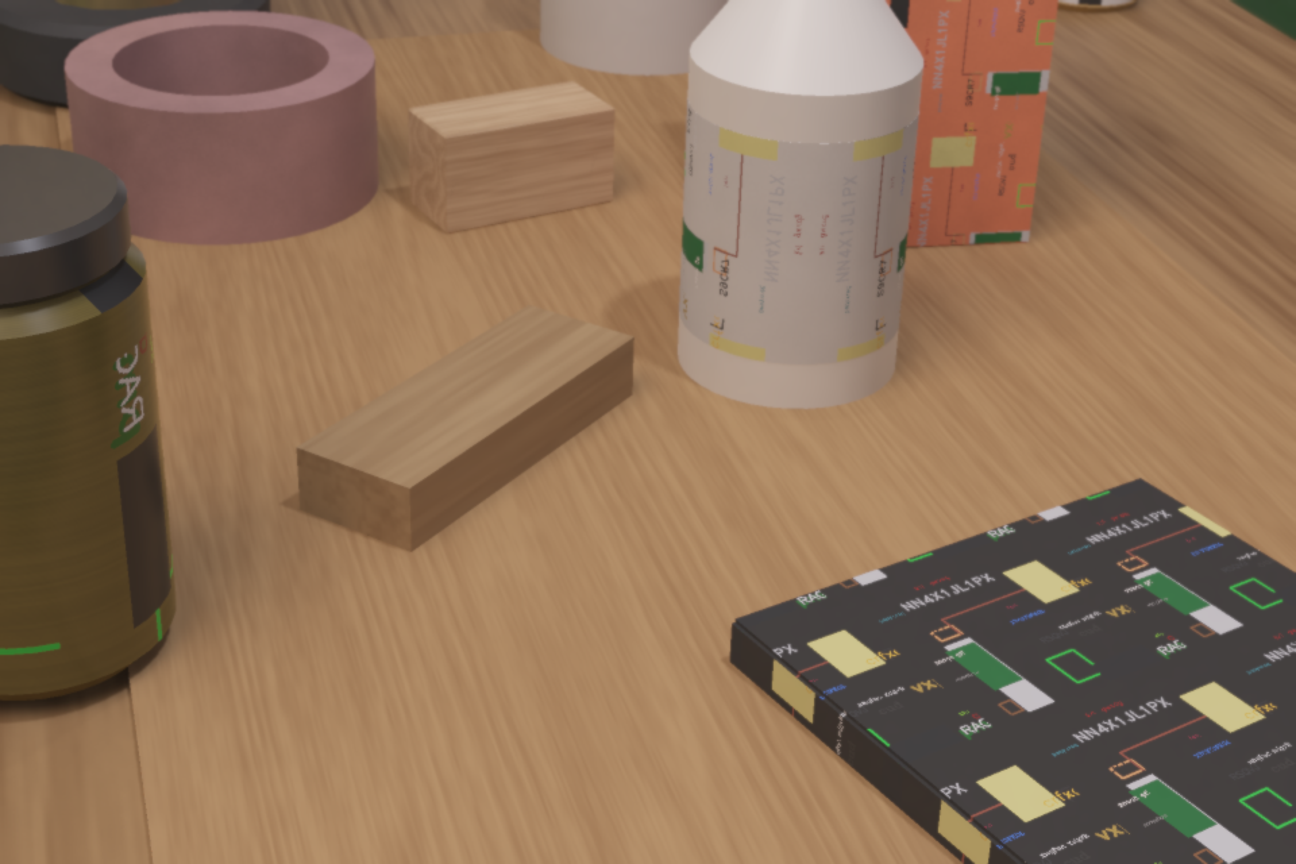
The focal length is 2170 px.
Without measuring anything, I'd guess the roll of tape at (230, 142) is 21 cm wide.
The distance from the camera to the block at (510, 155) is 76 cm.
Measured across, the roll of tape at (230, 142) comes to 10 cm.
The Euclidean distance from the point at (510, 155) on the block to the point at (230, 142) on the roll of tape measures 10 cm.
